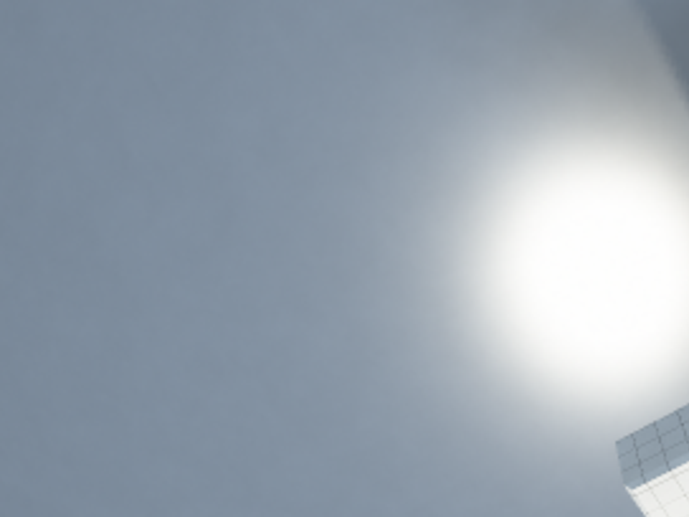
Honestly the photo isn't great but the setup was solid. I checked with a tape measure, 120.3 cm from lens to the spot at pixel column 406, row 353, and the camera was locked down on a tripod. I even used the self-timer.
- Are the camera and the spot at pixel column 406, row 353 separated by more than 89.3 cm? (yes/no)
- Yes.
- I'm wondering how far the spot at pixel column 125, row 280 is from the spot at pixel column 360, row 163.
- The spot at pixel column 360, row 163 and the spot at pixel column 125, row 280 are 43.9 cm apart.
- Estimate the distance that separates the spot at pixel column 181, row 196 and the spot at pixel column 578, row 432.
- Going straight from the spot at pixel column 181, row 196 to the spot at pixel column 578, row 432 covers 72.8 cm.
